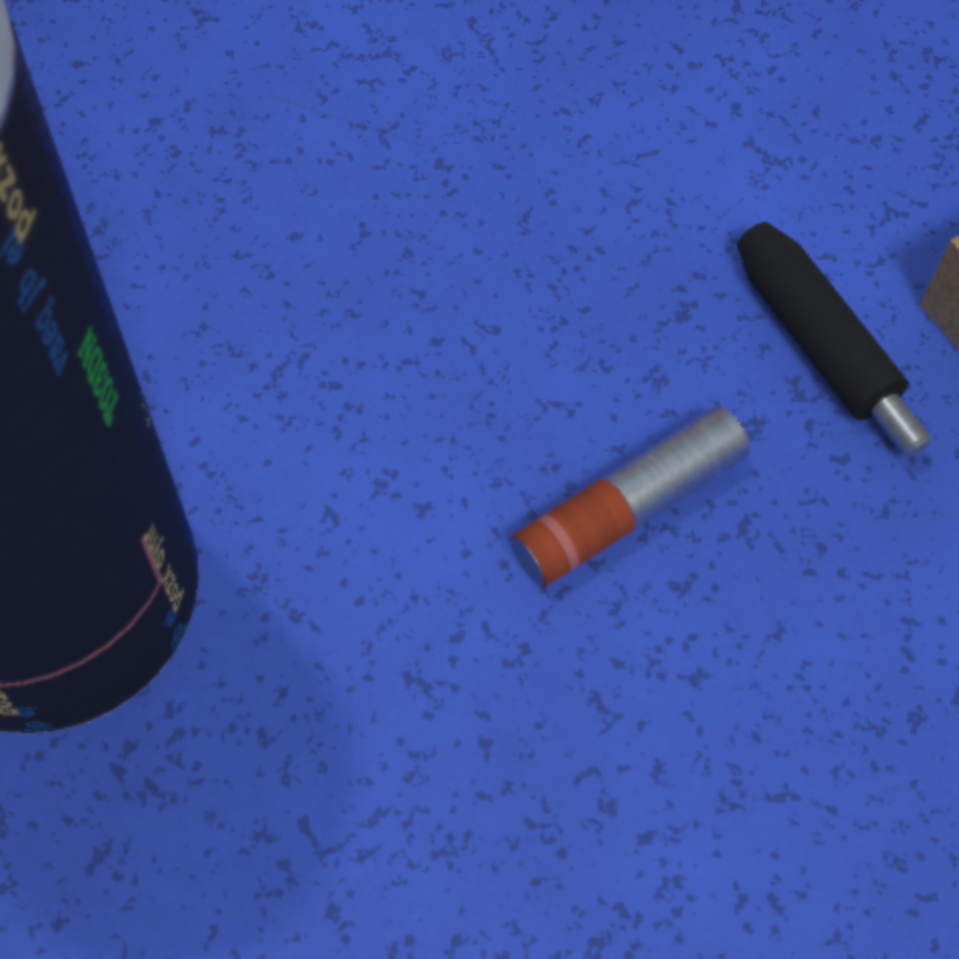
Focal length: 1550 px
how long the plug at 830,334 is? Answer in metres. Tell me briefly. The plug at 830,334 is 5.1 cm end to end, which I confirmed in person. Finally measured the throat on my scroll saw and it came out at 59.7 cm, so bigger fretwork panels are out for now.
0.051 m.
